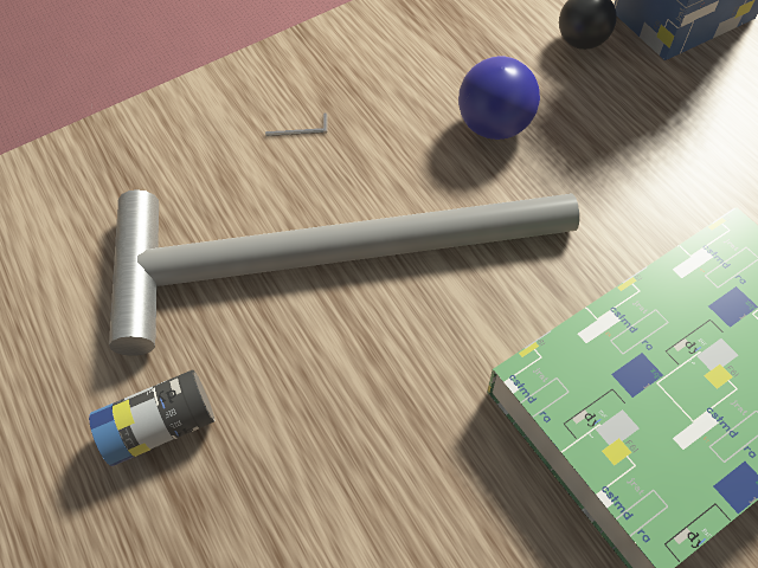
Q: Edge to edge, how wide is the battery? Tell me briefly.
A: Looks like 32 millimetres.
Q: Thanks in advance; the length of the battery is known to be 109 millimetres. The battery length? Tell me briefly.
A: 109 millimetres.
